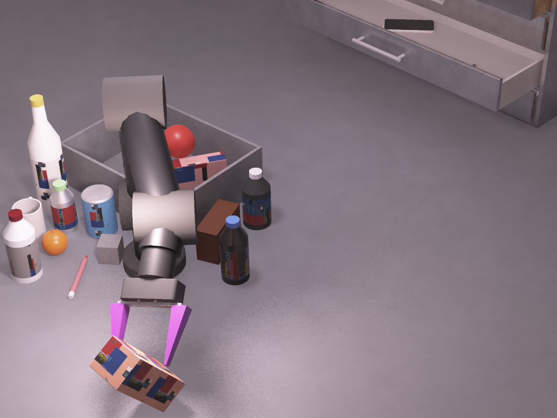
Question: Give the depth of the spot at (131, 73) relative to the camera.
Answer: 3.1 m.

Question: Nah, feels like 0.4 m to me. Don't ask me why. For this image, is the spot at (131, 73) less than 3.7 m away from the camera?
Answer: Yes.

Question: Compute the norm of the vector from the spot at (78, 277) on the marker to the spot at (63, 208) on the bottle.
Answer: 0.2 m.

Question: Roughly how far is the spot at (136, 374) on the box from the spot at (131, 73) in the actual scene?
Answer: 1.4 m.

